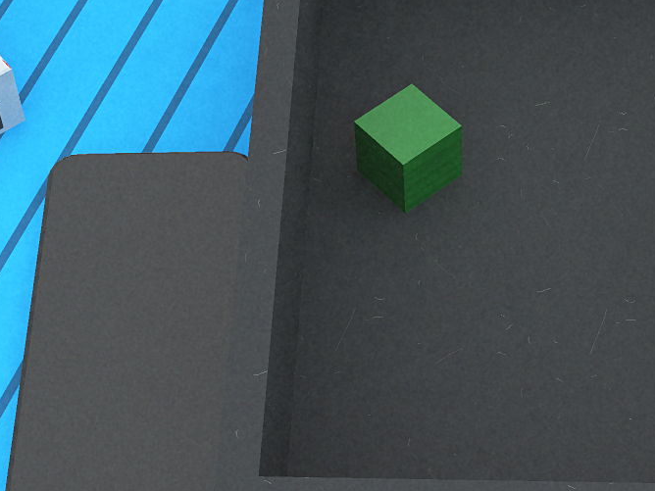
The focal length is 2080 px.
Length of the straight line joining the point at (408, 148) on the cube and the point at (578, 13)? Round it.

About 11 centimeters.

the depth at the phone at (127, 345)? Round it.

About 70 centimeters.

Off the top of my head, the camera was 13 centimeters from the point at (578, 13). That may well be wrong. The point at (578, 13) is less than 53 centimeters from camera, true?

No.

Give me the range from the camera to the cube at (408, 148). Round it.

About 71 centimeters.

